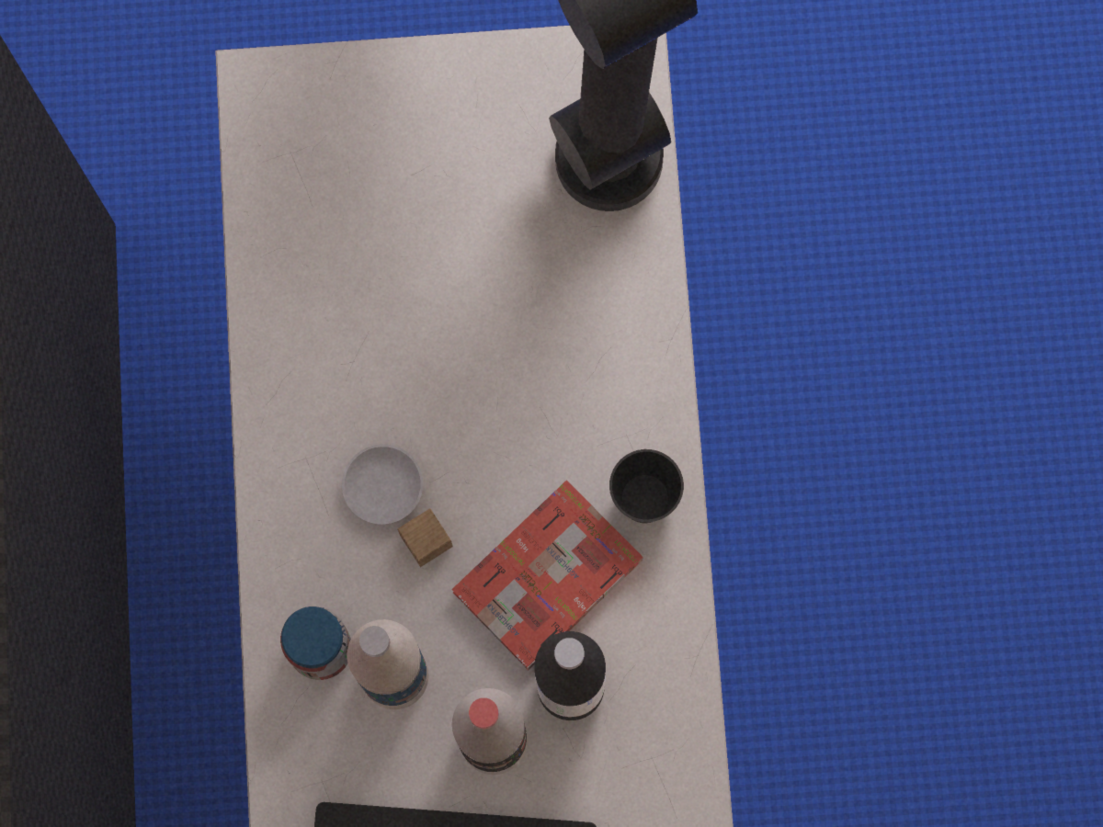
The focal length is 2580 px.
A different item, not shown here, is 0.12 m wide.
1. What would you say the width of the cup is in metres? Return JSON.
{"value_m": 0.08}
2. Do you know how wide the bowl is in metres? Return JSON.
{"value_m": 0.09}
